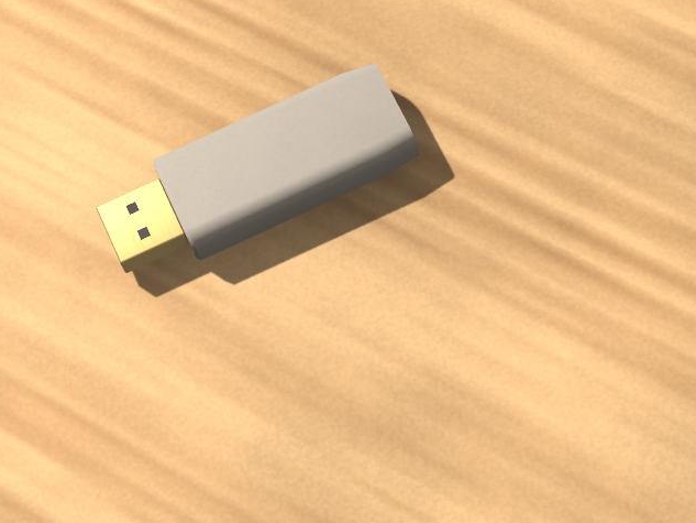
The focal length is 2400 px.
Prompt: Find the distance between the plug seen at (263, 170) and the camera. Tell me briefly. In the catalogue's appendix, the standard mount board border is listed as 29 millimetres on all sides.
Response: Close to 403 millimetres.

